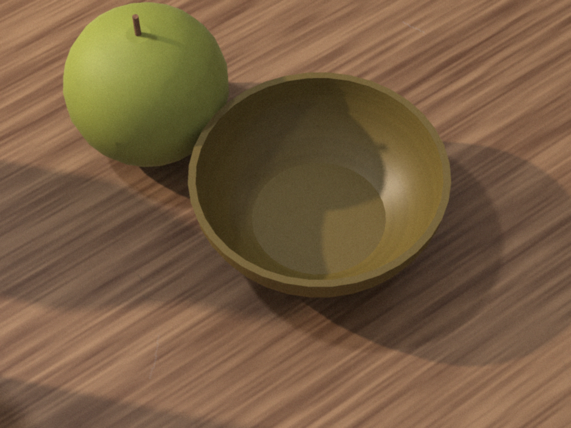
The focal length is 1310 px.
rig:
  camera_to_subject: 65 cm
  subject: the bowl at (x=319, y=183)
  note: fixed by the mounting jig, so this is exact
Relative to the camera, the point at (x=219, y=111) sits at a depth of 63 cm.
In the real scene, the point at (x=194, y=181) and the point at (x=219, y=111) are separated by 4.3 cm, point to point.
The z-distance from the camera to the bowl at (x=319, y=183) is 65 cm.
